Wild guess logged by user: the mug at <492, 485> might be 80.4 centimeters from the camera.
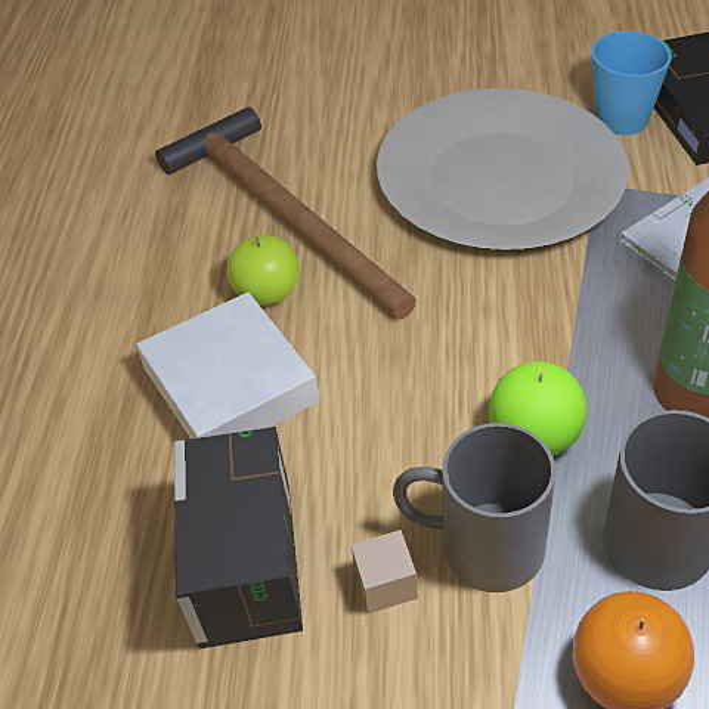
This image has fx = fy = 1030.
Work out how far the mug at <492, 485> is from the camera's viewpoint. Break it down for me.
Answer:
Actual size ~ 10.3 cm
Edges: (445, 545), (551, 453)
Apparent size = sqrt((551 - 445)**2 + (545 - 453)**2) = 140 px
Depth = focal length * actual size / apparent size = 1030 * 10.3 / 140 = 75.8 cm
